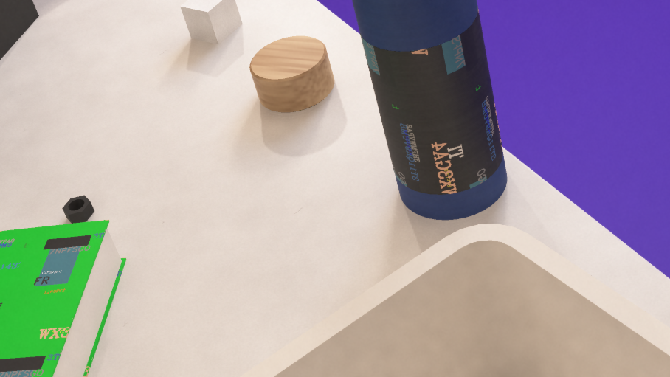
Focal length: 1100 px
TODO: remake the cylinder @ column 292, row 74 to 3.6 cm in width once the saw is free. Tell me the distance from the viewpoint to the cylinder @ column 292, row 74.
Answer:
56.6 cm.
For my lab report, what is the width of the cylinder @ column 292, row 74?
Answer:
4.1 cm.
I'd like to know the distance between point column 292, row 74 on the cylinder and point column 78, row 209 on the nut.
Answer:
12.8 cm.
